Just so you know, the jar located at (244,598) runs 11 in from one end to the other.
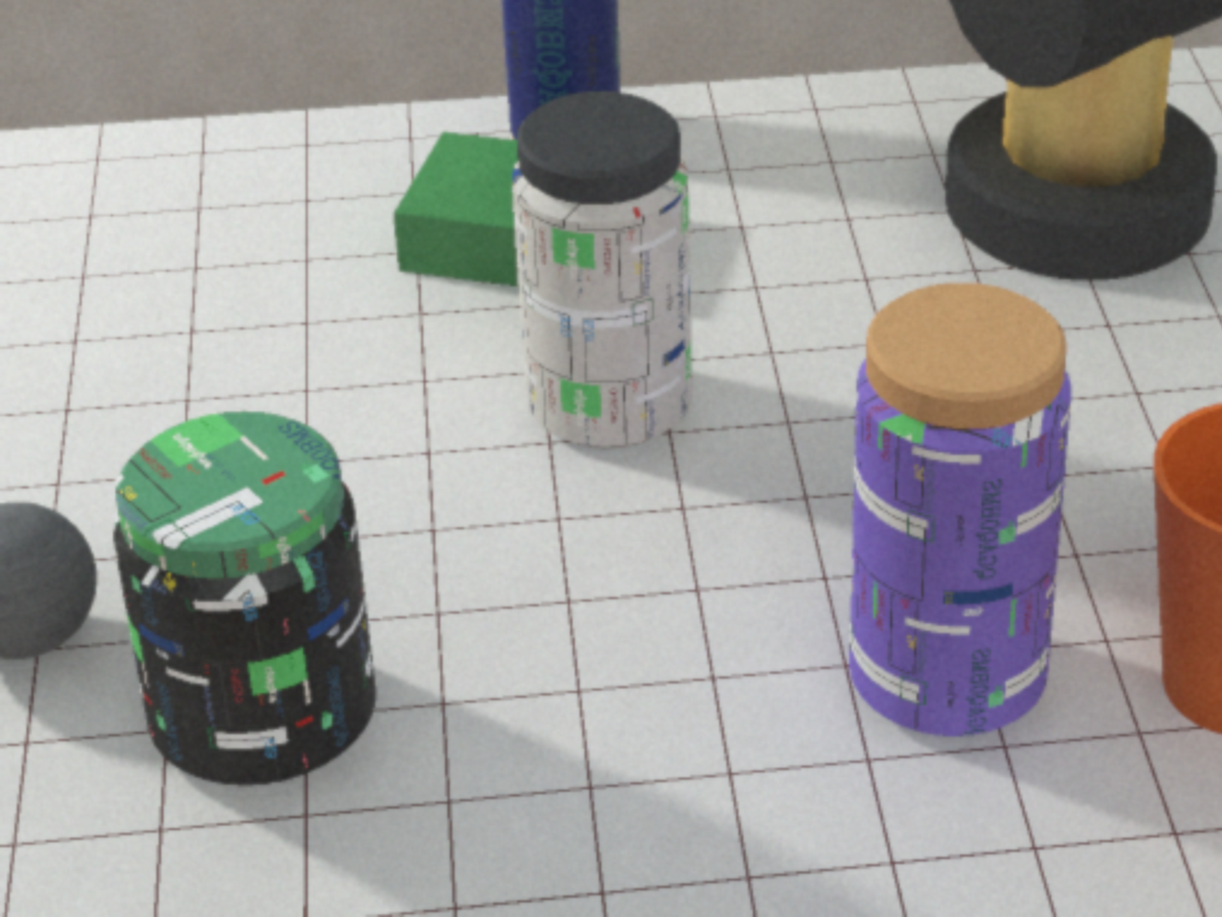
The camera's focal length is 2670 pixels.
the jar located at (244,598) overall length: 11 in.
